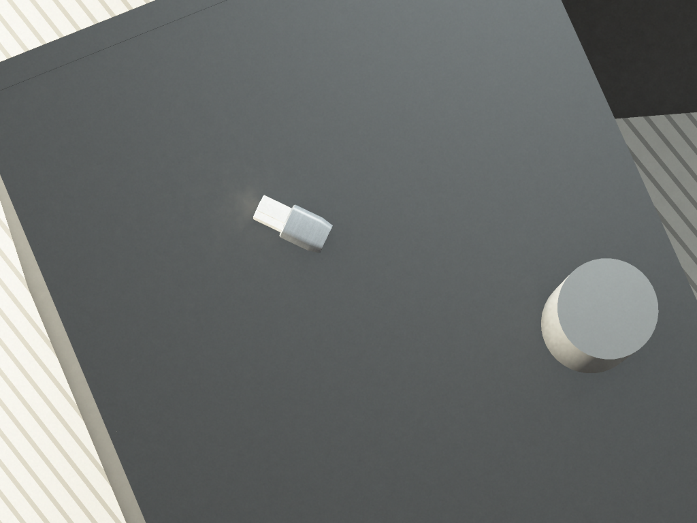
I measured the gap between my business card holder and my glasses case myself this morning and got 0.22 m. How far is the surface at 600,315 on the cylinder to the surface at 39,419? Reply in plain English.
About 0.72 m, straight-line.
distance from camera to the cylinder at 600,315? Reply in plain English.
I'd estimate 1.21 m.
